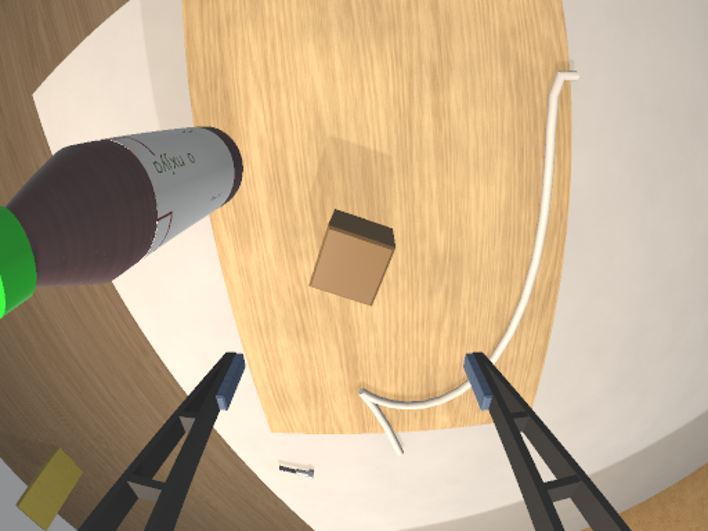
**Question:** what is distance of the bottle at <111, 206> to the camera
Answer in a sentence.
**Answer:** It's 9.5cm away.

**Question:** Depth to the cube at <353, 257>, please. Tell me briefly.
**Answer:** Approximately 18.5cm.

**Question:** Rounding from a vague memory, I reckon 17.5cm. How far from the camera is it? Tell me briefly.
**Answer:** Around 18.5cm.

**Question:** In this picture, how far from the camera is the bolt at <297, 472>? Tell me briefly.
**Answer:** 31.1cm or so.

